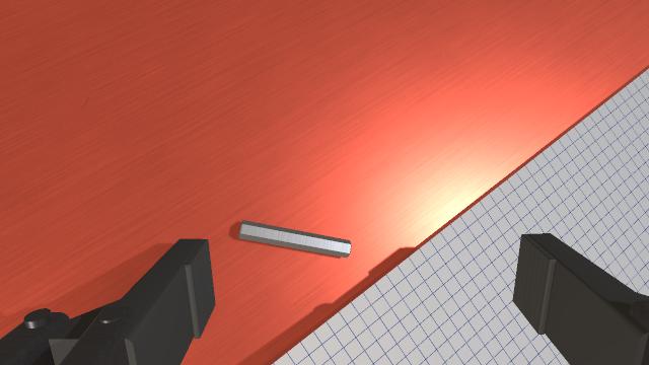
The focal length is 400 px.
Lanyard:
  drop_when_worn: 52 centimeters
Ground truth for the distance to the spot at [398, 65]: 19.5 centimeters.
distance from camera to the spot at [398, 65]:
19.5 centimeters
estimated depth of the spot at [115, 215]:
15.6 centimeters
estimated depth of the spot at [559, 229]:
119.7 centimeters
